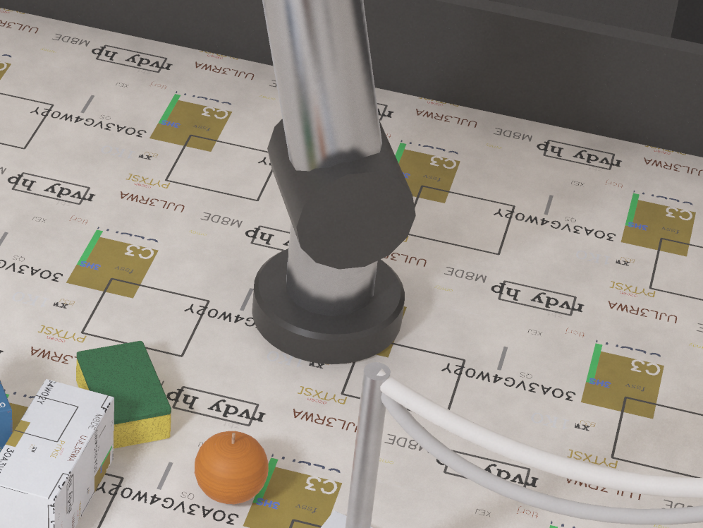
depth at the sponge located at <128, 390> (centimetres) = 175
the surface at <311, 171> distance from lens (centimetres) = 175
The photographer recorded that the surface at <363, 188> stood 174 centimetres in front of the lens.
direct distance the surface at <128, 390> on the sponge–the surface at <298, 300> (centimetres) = 18
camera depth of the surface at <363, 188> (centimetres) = 174
